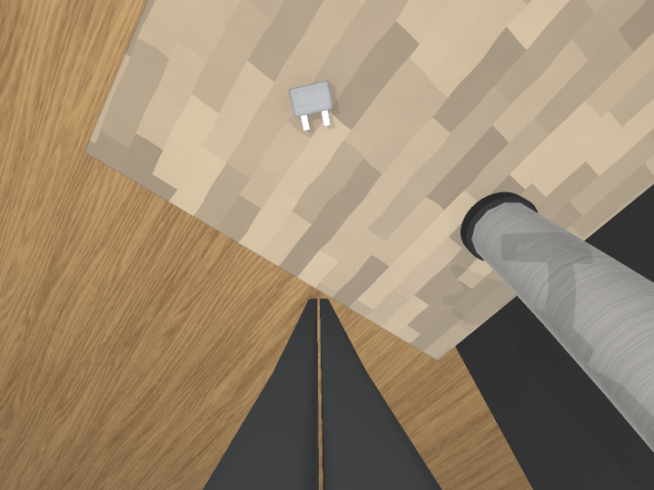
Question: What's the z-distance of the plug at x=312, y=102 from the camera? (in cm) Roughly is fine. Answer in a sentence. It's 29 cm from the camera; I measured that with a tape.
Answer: The range from the camera to the plug at x=312, y=102 is 29 cm.

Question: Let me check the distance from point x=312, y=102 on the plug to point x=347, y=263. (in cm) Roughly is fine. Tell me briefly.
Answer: Straight-line distance, point x=312, y=102 on the plug to point x=347, y=263: 19 cm.

